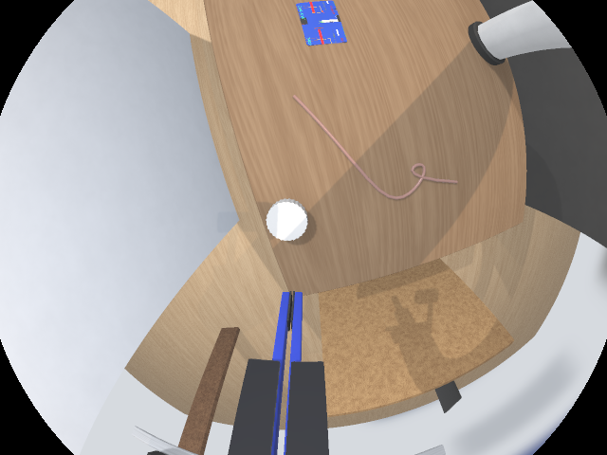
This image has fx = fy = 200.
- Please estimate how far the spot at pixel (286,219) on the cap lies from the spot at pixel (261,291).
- 1015 mm
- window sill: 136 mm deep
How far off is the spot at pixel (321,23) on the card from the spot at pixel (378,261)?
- 360 mm
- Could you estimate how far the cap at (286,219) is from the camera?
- 252 mm
